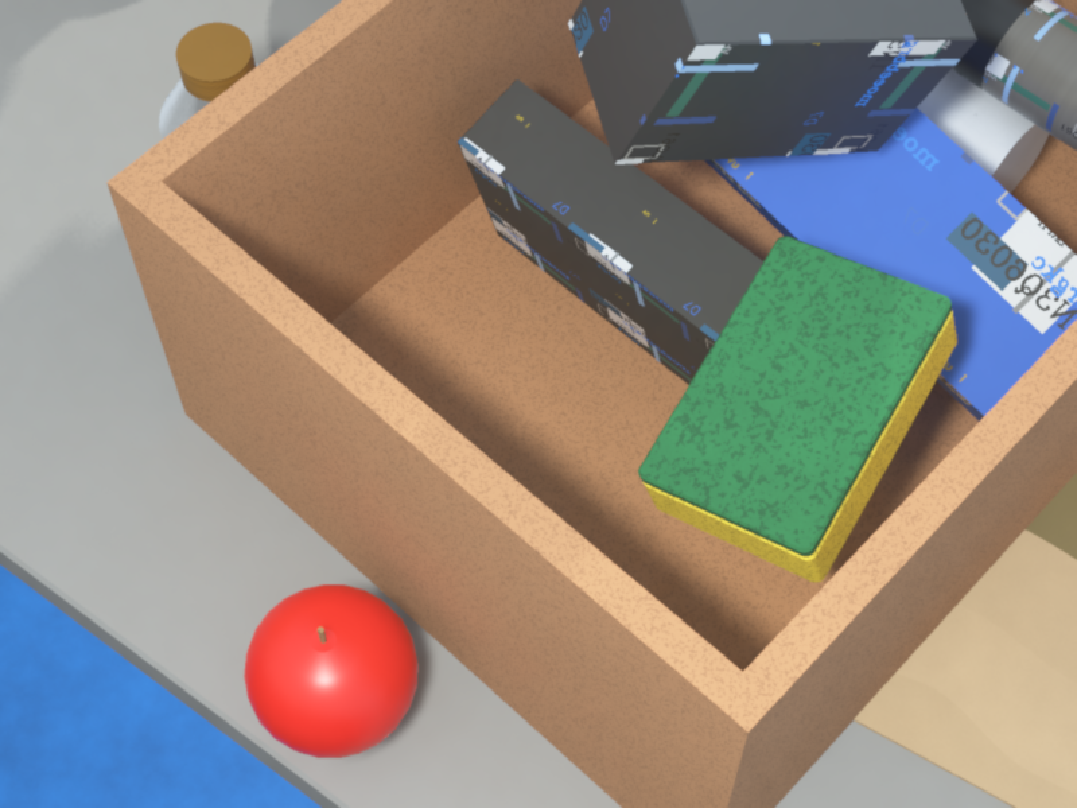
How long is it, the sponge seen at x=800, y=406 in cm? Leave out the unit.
11.4
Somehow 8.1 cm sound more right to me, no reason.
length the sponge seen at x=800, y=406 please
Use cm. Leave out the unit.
11.4
